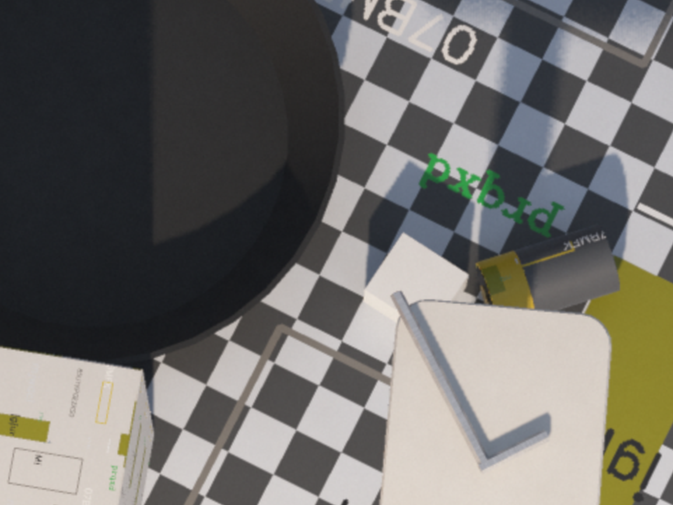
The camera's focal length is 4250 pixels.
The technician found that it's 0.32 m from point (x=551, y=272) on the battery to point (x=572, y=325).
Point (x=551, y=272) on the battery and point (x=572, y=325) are 0.32 m apart.
